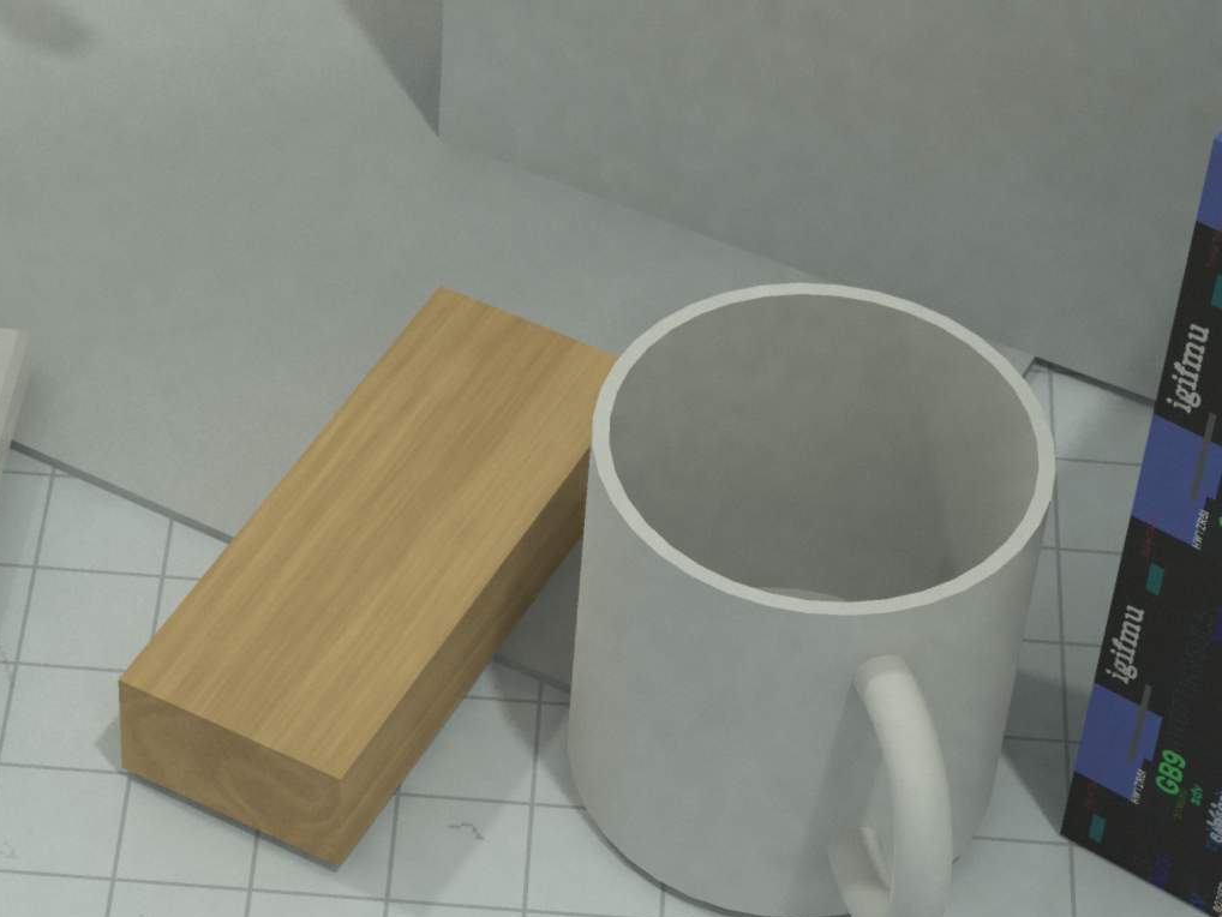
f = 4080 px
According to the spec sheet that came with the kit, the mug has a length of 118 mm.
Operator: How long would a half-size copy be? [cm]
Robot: 5.9 centimetres
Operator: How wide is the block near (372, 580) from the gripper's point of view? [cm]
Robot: 5.4 centimetres
